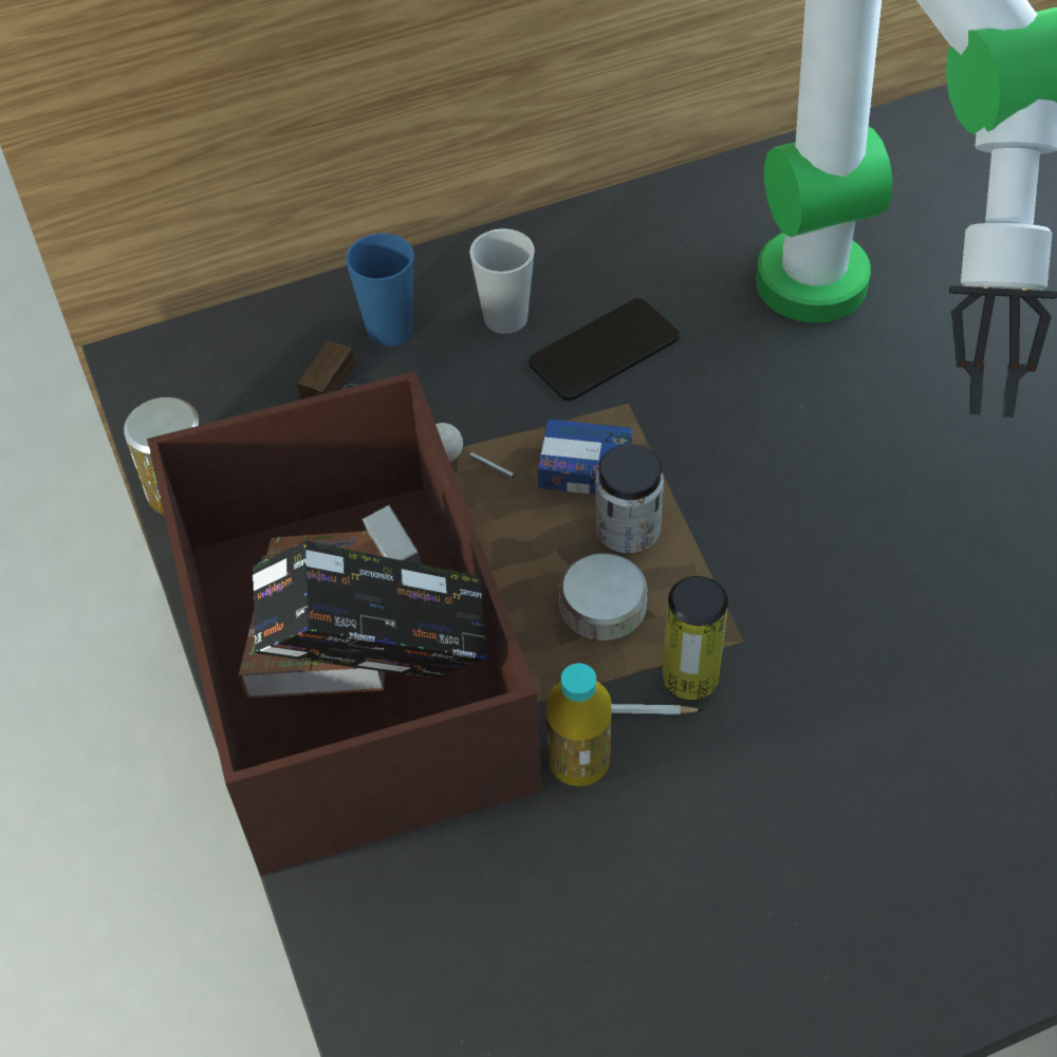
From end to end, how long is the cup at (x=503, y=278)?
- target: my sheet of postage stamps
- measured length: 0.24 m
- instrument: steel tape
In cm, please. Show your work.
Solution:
Depth ≈ 176.3 cm
Edges: (502, 229), (502, 333)
Size in pixels = 333 - 229 = 104 px
Focal length ≈ 1590 px
Real size = depth × size in pixels / focal length = 176.3 × 104 / 1590 = 11.5 cm
